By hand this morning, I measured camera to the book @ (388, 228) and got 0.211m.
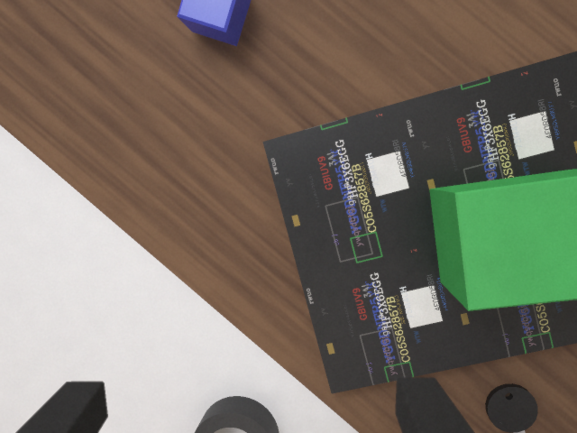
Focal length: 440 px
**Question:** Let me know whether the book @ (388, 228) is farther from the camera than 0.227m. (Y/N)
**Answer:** N

